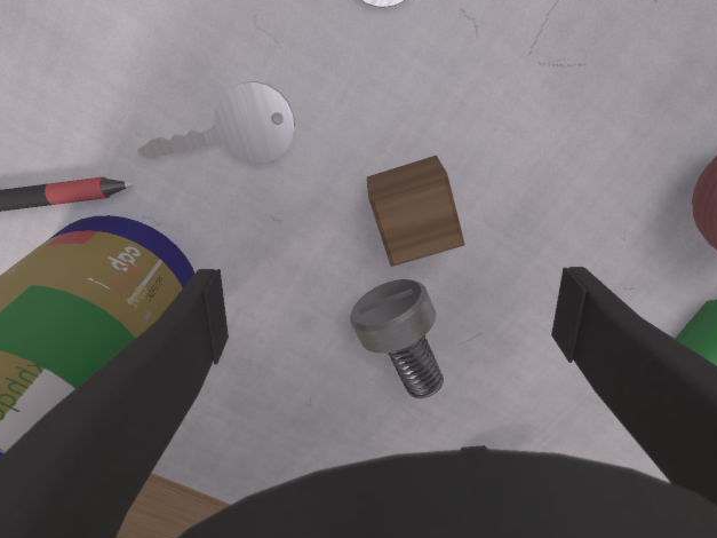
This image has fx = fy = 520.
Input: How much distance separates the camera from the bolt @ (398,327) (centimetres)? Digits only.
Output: 17.7
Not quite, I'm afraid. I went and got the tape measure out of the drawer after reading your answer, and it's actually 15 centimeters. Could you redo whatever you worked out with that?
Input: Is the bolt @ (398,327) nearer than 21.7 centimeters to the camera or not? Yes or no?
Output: Yes.
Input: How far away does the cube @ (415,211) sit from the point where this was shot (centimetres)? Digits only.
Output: 13.8
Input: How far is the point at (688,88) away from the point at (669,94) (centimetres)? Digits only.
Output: 0.5
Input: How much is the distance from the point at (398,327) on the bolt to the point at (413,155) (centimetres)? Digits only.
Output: 5.1
